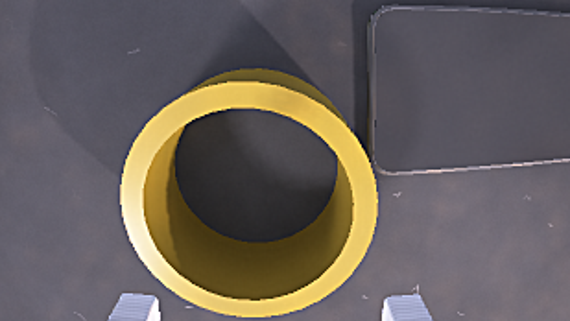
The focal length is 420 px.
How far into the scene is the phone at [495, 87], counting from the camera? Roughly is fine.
Looks like 17 cm.
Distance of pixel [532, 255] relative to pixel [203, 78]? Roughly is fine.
Straight line: 20 cm.
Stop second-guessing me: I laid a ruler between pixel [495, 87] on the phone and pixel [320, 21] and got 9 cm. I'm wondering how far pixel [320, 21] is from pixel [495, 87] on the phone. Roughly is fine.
I'll go with the given 9 cm.
